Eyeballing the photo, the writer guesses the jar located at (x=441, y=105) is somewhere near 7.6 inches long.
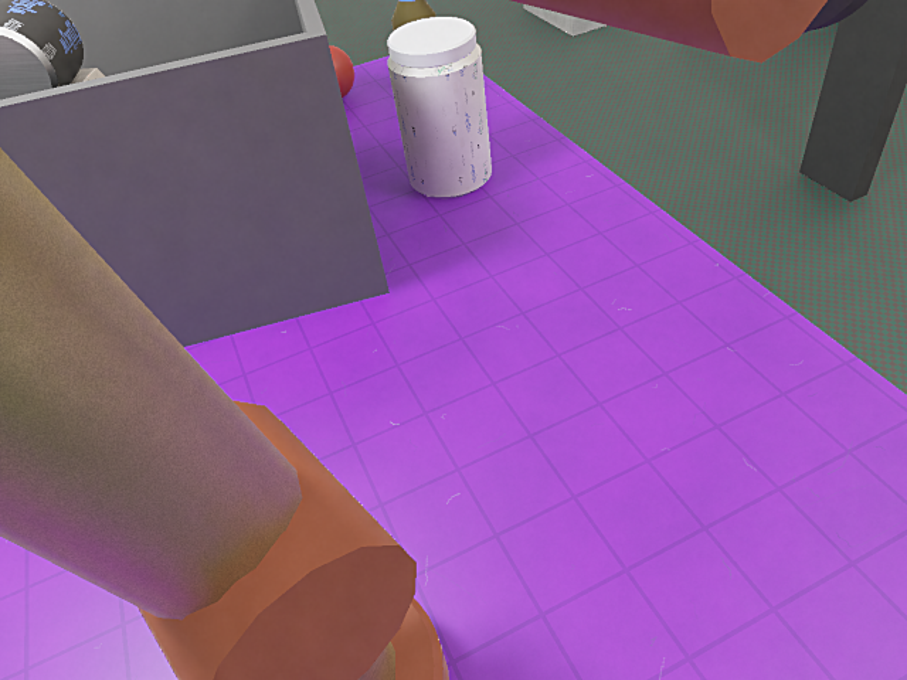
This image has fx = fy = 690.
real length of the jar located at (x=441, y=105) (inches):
6.4
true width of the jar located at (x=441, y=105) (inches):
3.2
